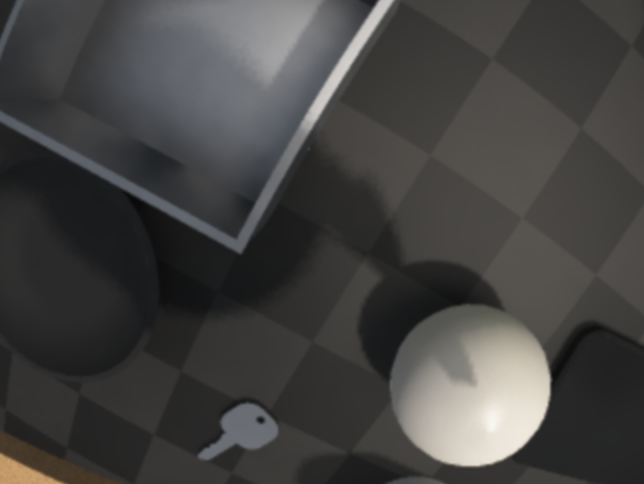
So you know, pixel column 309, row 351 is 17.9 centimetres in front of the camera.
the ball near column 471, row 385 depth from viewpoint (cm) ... 12.3
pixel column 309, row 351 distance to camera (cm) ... 17.9
